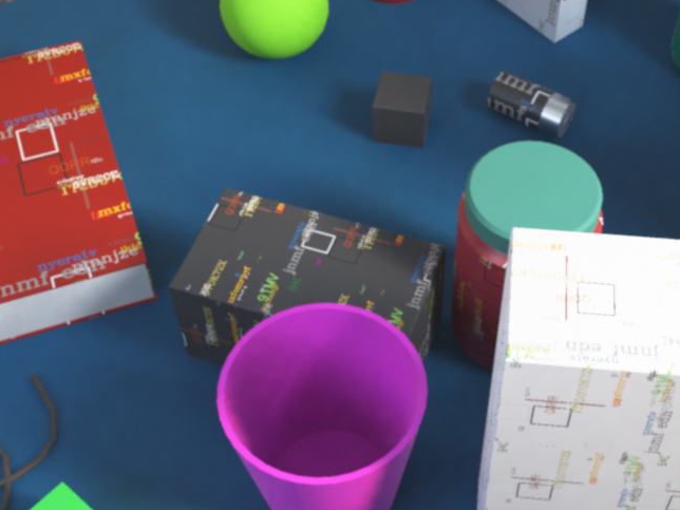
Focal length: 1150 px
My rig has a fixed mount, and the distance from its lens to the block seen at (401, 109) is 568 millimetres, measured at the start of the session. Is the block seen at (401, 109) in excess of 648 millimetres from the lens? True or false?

false

